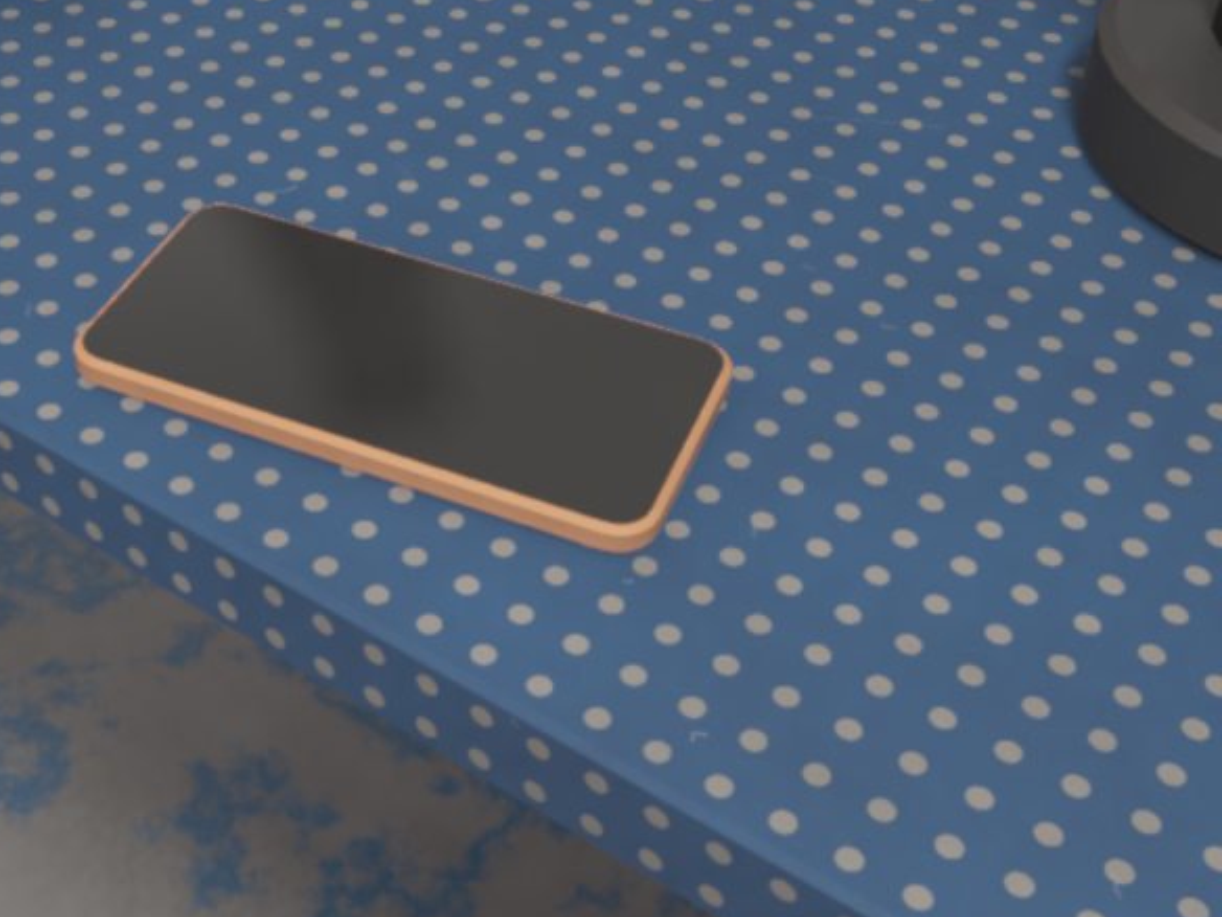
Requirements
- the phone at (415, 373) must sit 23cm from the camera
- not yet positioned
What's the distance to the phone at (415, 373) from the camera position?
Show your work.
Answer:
Actual span ≈ 15.0 cm
Edges: (135, 275), (693, 458)
Span in pixels = √((693 − 135)² + (458 − 275)²) = 587 px
Focal length ≈ 1960 px
Depth = focal length × actual span ÷ span in pixels = 1960 × 15.0 ÷ 587 = 50.1 cm
